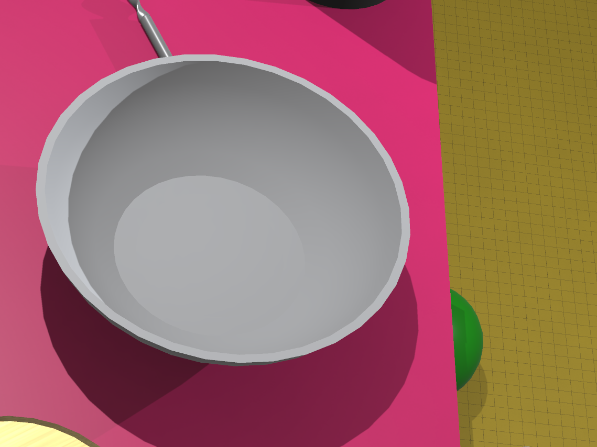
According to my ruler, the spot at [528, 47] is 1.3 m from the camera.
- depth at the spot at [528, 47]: 1.3 m
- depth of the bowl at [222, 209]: 0.648 m
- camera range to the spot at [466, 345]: 1.056 m
